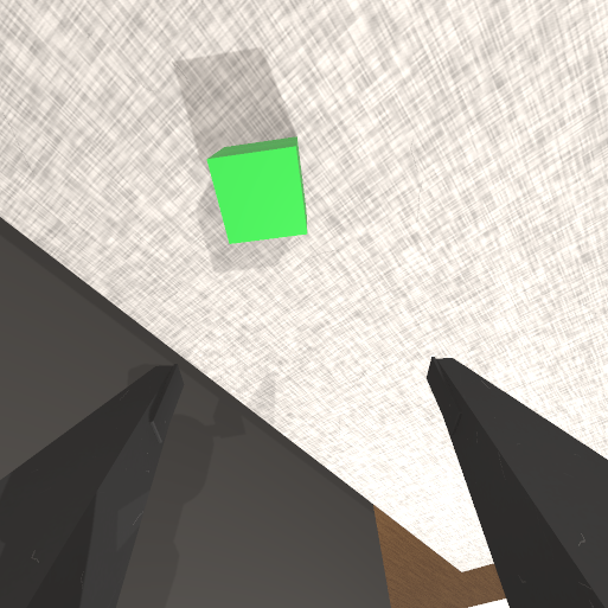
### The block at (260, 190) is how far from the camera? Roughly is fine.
16 cm

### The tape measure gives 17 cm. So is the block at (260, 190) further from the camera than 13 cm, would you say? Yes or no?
Yes

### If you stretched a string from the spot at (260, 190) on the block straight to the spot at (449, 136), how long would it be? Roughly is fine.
12 cm

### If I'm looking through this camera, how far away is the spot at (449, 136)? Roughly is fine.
20 cm

